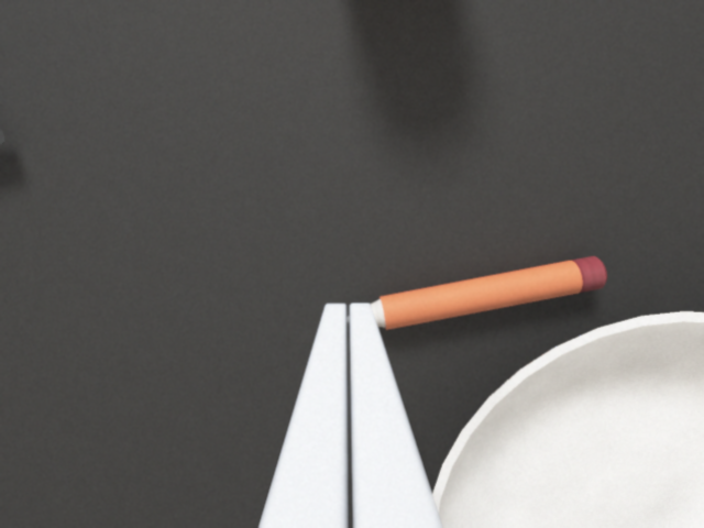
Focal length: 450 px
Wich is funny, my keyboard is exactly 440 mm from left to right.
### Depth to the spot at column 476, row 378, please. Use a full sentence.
Measured from the camera, the spot at column 476, row 378 is 164 mm away.

